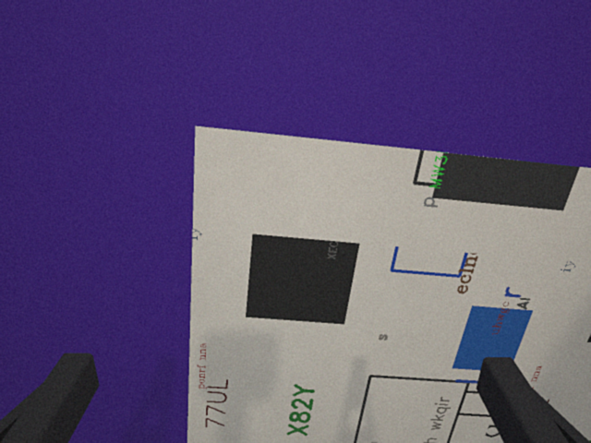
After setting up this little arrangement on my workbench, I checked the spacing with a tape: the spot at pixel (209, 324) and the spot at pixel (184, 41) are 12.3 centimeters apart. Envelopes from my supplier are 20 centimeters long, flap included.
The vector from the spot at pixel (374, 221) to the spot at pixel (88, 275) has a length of 12.8 centimeters.
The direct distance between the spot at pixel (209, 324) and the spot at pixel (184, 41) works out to 12.3 centimeters.
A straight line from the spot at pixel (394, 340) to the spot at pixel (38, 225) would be 16.9 centimeters long.
